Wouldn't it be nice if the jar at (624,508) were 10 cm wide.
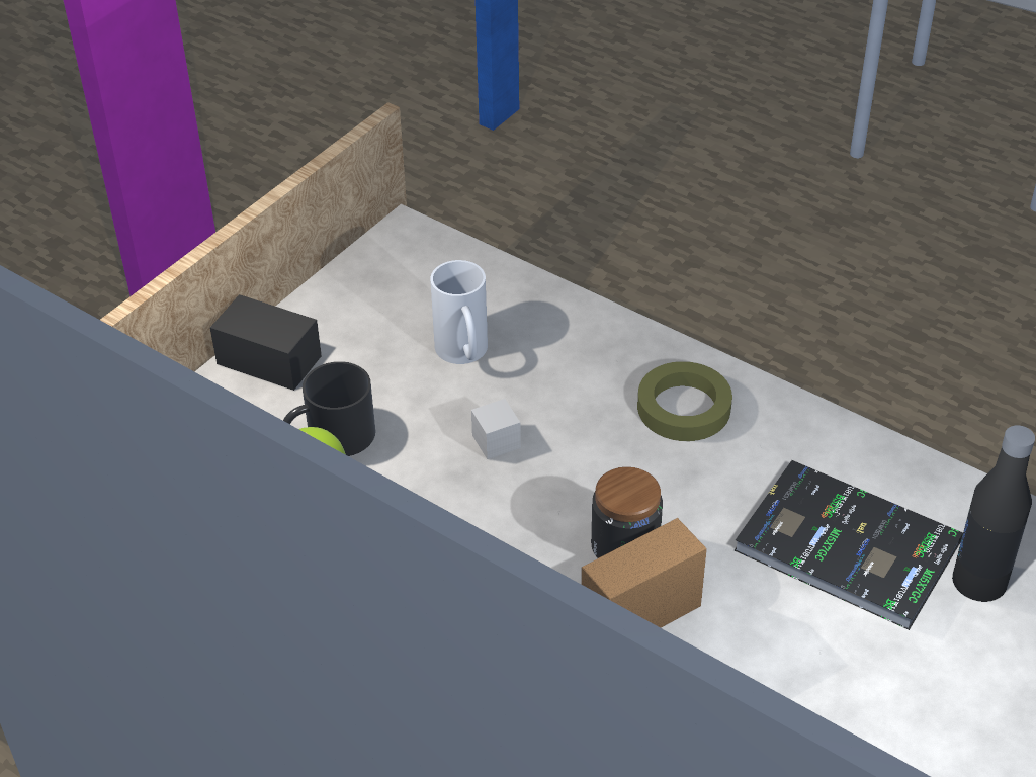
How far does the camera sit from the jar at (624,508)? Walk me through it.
True size ≈ 7.6 cm
Endpoints: (592, 512), (662, 512)
Size in the image = 662 − 592 = 70 px
Focal length ≈ 1710 px
Distance = focal length × true size ÷ size in the image = 1710 × 7.6 ÷ 70 = 185.7 cm
